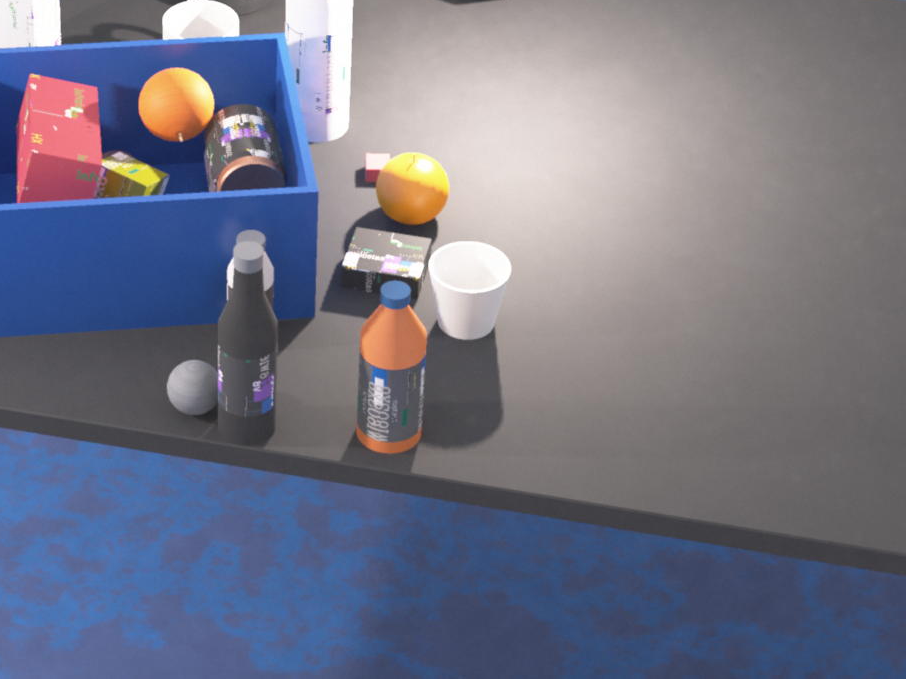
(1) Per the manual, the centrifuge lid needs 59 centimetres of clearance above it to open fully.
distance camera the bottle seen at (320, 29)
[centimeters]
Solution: ~332 centimetres
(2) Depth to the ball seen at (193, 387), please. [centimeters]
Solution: ~300 centimetres
